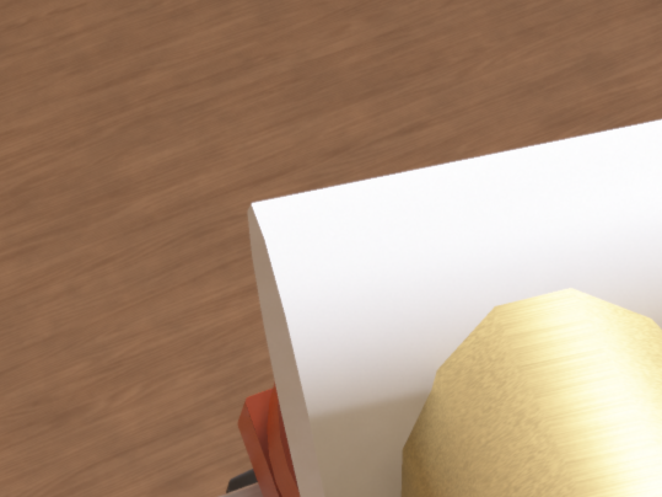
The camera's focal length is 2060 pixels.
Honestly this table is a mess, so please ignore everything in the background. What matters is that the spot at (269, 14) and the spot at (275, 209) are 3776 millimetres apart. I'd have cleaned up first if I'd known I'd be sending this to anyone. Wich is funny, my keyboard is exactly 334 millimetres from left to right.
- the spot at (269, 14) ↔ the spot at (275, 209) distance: 3776 millimetres.
